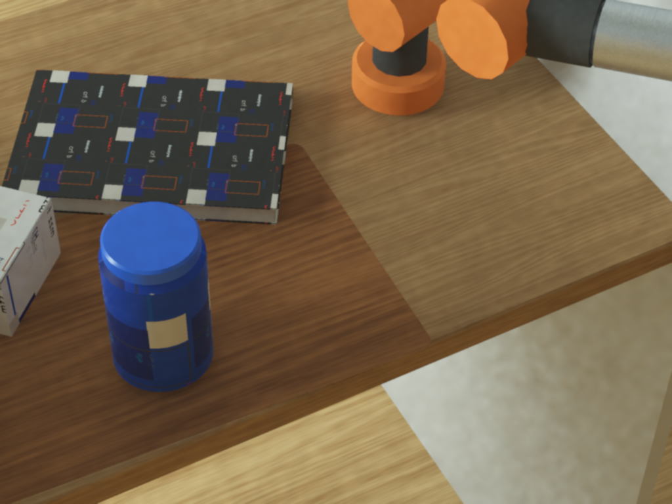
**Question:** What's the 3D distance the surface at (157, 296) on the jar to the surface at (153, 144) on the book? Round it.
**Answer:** 0.28 meters.

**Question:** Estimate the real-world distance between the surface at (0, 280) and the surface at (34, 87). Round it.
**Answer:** 0.28 meters.

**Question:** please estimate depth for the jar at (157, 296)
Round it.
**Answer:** 1.15 meters.

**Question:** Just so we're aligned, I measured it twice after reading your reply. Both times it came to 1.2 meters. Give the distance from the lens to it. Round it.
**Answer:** 1.2 meters.

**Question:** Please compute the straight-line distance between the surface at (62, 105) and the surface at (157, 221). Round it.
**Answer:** 0.32 meters.

